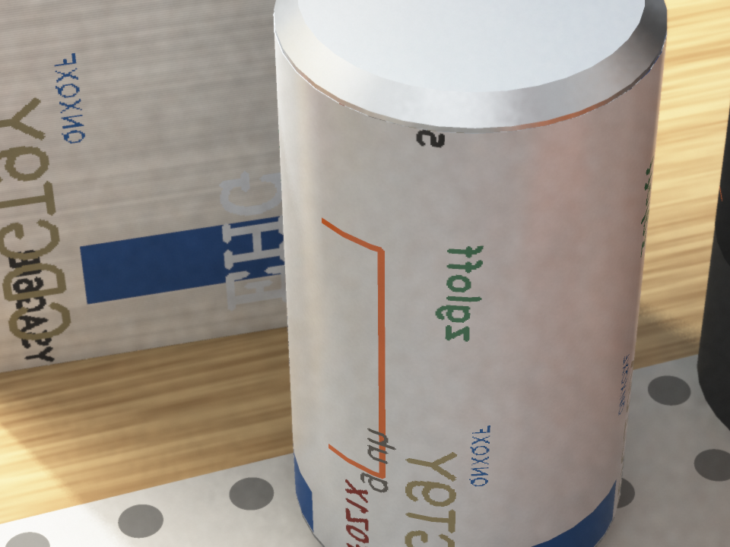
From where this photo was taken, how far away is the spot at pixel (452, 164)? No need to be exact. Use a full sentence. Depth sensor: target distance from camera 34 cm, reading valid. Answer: The distance between the lens and the spot at pixel (452, 164) is 34 cm.
